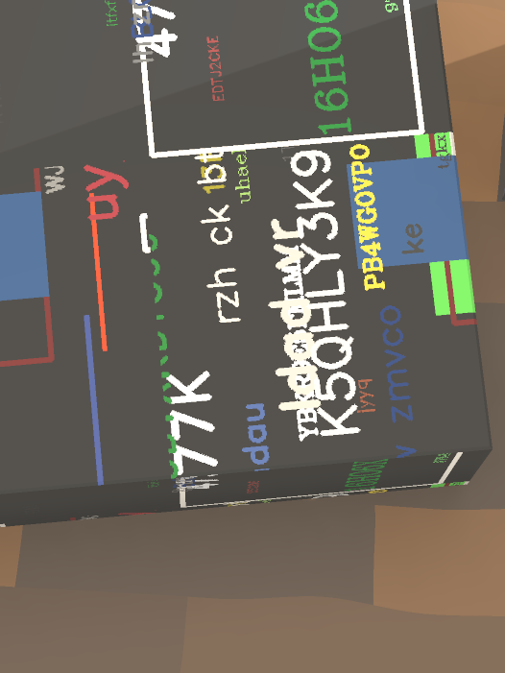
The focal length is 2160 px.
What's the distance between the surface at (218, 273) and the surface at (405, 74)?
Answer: about 0.076 meters
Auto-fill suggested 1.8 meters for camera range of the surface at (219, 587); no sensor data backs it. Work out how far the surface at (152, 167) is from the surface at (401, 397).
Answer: about 0.092 meters
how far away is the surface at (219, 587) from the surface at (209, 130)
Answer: about 0.131 meters
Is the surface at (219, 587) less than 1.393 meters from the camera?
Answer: yes
